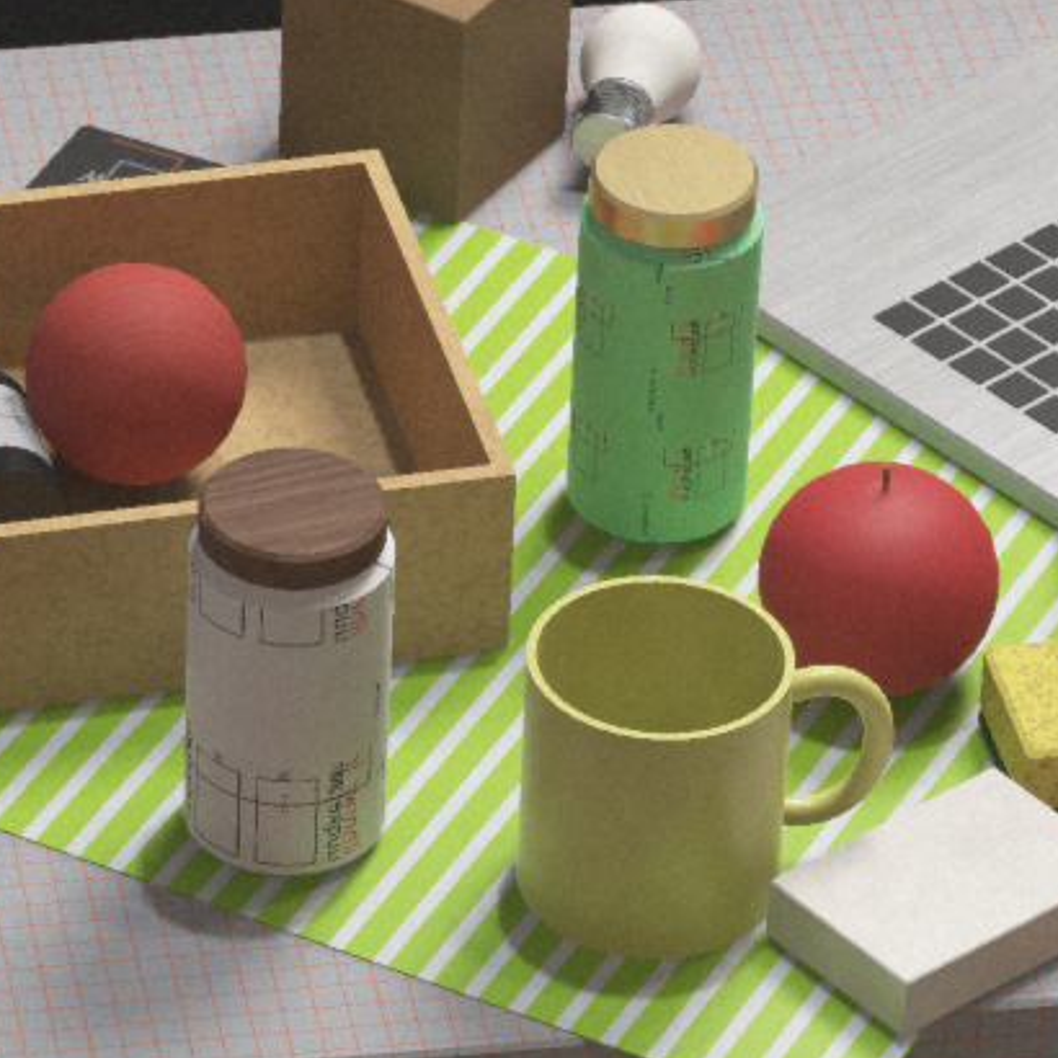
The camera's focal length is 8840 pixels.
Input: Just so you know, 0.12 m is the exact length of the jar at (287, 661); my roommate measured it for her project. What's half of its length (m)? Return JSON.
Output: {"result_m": 0.06}
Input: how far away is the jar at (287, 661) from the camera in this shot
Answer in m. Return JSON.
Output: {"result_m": 2.38}
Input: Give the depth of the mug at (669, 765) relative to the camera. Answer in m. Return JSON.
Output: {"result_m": 2.36}
